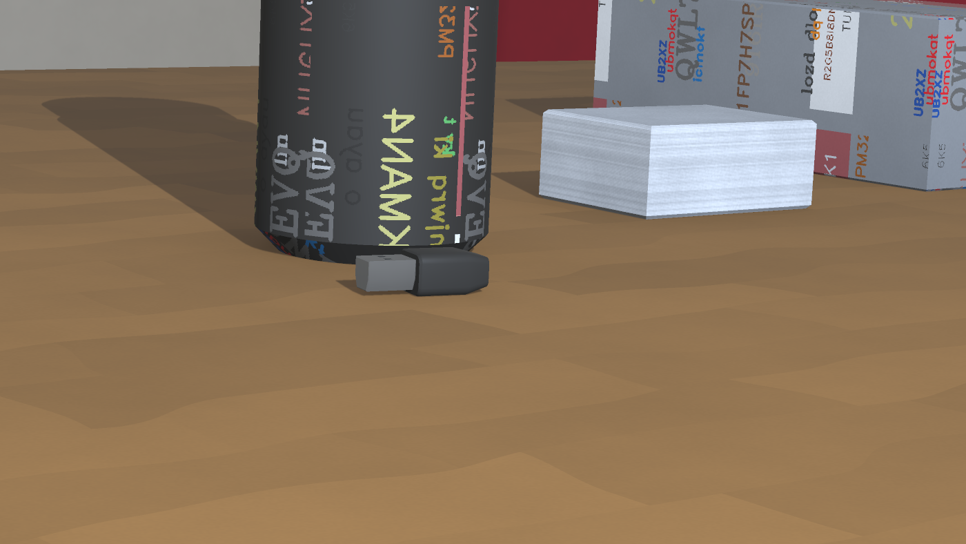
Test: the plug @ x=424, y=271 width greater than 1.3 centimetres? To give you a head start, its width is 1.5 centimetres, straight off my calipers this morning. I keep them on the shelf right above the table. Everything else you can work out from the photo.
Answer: yes
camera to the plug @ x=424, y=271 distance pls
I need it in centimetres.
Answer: 75.3 centimetres
